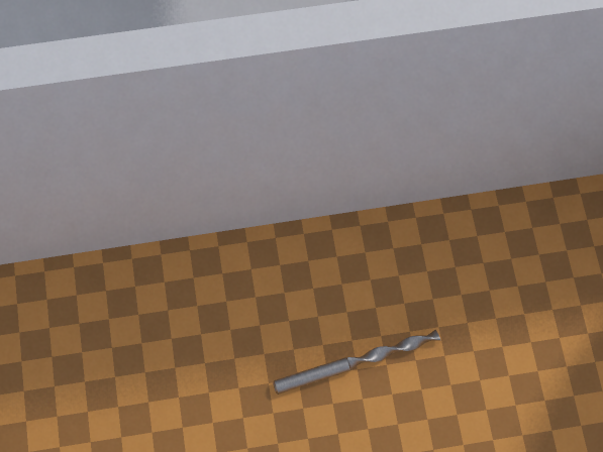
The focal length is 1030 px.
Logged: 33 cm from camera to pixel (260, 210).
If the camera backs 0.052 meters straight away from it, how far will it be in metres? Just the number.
0.382
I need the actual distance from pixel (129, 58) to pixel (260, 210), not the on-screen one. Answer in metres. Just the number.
0.108
